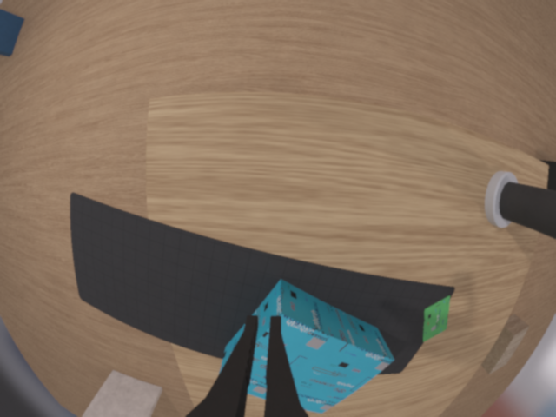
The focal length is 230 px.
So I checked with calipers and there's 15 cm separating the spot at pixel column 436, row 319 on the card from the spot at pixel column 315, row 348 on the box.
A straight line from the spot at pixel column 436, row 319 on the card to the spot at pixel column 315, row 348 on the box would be 15 cm long.
